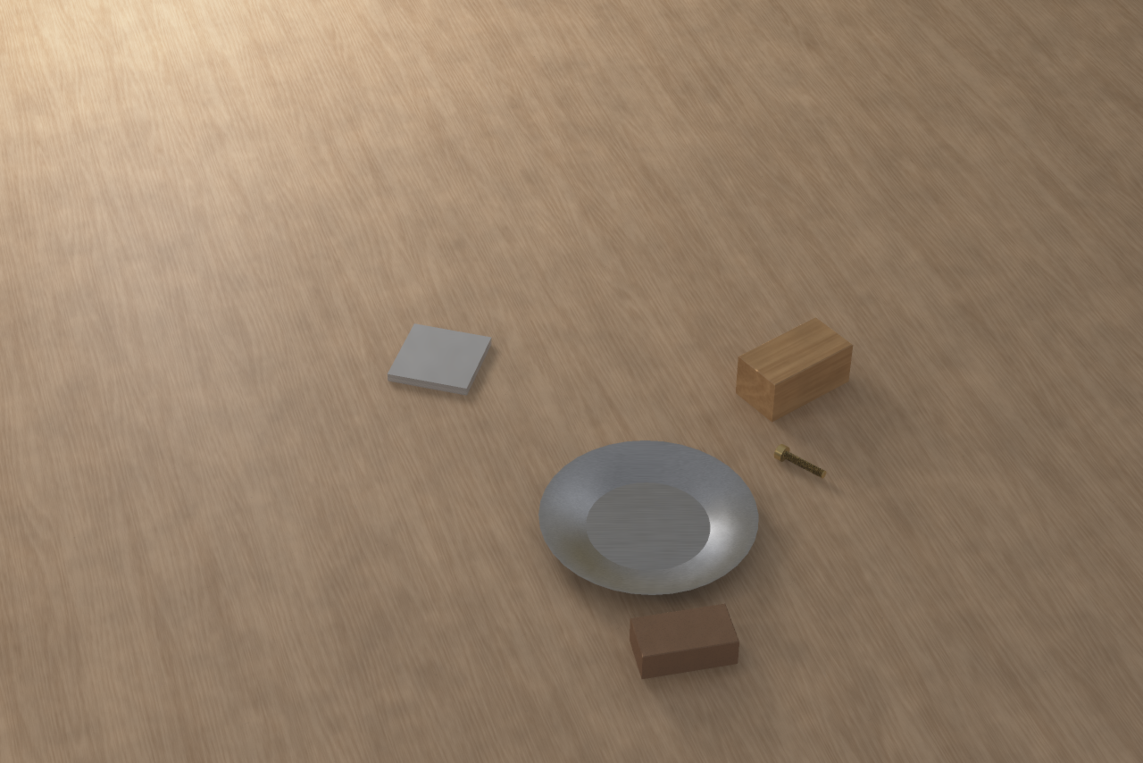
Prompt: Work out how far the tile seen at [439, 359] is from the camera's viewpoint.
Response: 1.96 m

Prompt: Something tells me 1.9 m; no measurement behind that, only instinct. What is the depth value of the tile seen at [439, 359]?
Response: 1.96 m

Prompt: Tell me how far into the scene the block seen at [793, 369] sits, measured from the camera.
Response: 1.89 m

